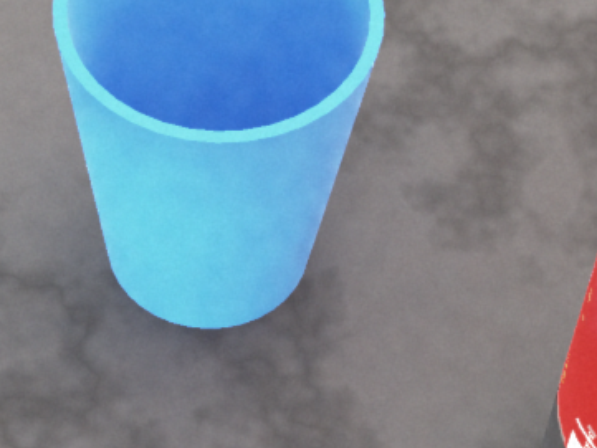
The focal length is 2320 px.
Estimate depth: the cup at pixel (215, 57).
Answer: 56.7 cm
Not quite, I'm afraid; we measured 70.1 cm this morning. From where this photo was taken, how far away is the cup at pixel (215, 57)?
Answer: 70.1 cm
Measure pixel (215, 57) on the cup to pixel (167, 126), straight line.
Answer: 9.7 cm
